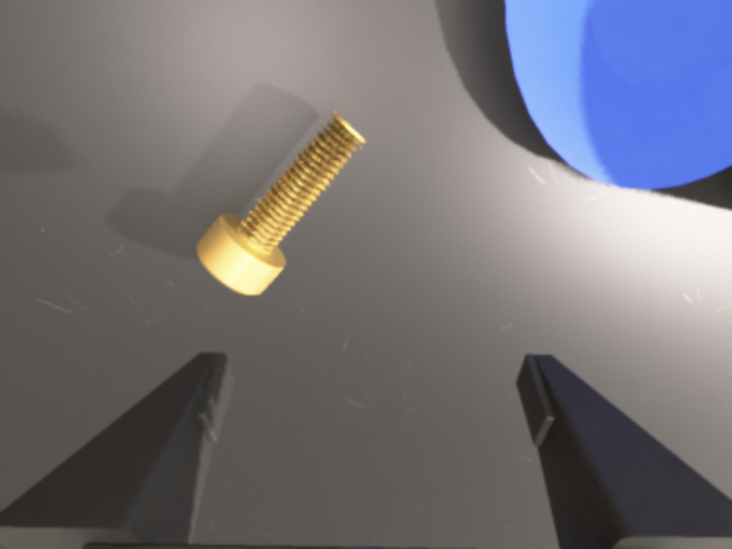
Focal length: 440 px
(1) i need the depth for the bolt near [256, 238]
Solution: 16.2 centimetres
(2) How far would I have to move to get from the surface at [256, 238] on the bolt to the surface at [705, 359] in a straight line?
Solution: 32.6 centimetres
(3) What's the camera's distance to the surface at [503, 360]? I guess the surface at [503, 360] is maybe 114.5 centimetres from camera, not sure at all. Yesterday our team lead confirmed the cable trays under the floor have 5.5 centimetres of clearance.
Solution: 26 centimetres
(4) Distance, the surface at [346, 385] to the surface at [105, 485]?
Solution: 16.2 centimetres
